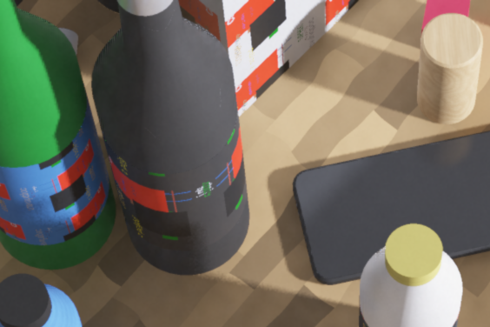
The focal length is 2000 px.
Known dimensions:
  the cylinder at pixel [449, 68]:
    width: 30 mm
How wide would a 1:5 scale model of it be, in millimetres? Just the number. 6
